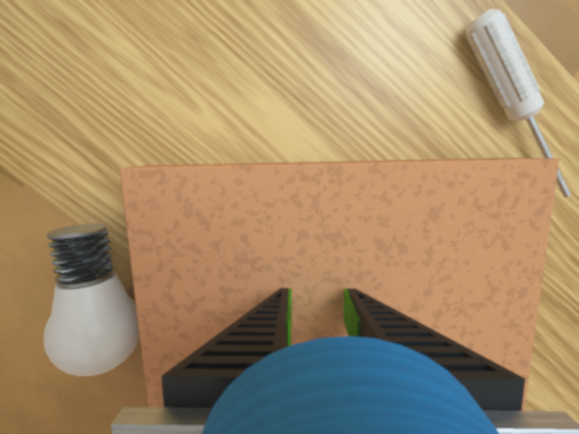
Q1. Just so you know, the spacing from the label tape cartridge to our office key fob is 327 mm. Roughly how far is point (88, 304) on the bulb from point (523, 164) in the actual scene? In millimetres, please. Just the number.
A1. 208

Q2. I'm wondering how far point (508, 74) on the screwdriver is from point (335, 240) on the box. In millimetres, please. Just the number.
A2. 115

